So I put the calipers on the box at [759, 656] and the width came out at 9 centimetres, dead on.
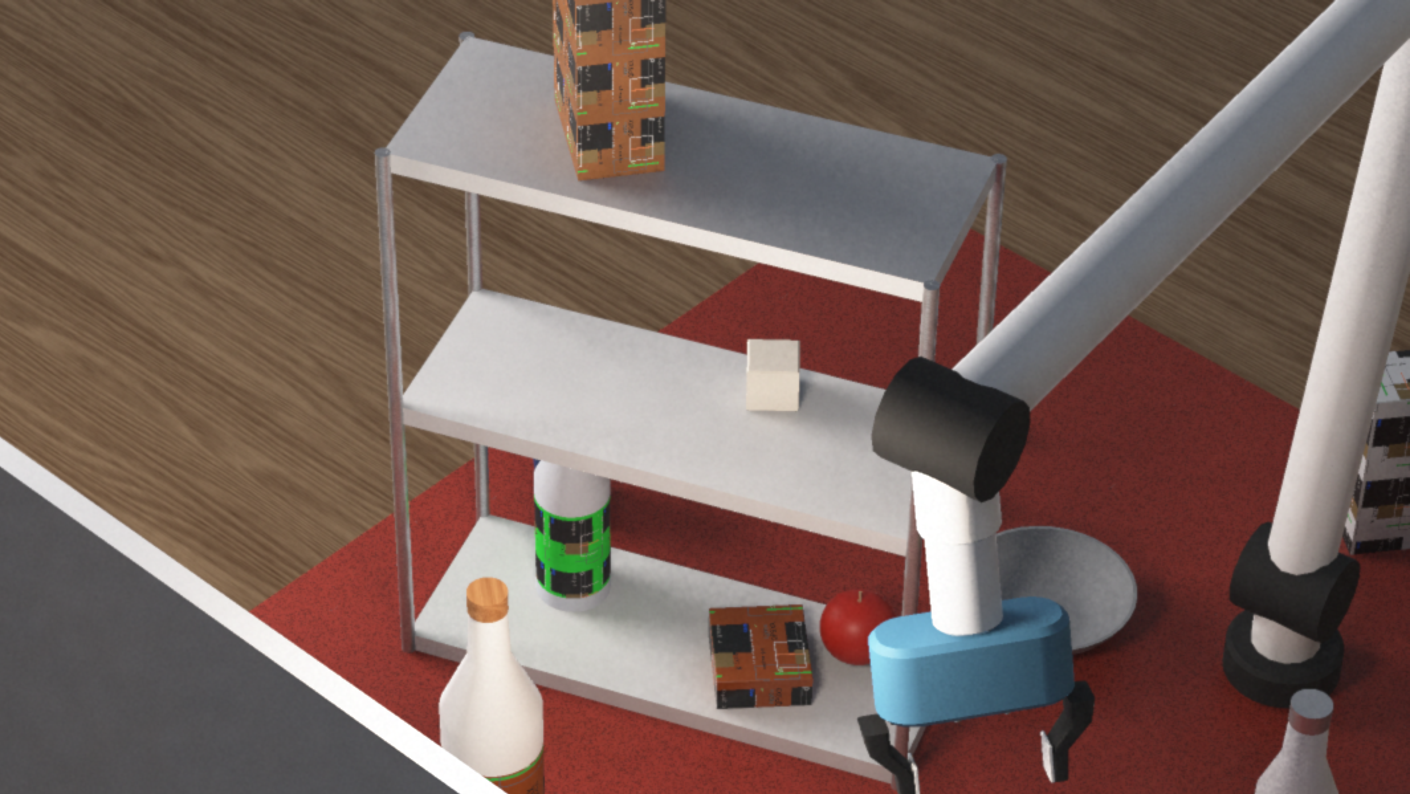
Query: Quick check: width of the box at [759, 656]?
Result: 9 centimetres
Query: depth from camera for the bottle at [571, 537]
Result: about 366 centimetres
